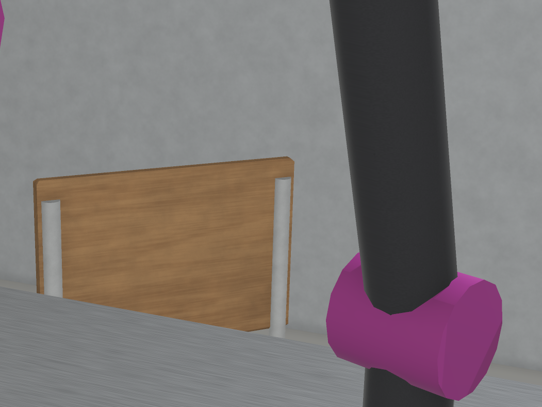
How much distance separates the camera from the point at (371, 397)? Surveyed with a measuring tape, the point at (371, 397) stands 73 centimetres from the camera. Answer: 73 centimetres
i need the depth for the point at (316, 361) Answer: 111.9 centimetres
